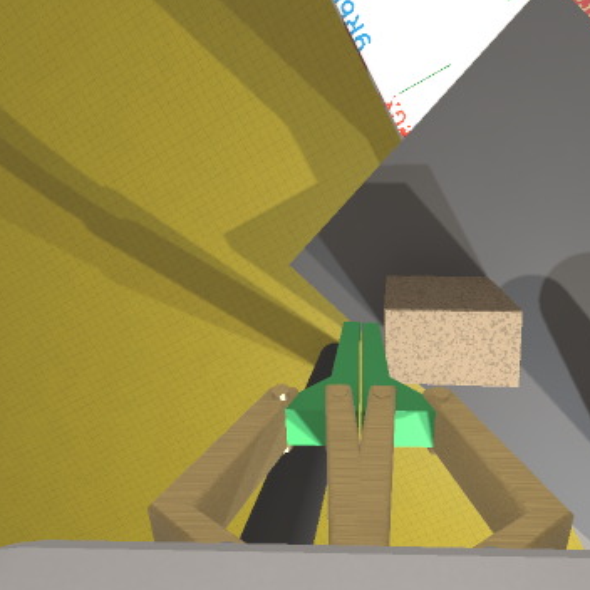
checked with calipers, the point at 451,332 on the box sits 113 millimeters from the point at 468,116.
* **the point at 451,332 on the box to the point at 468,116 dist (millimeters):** 113
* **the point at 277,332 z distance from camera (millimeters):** 819
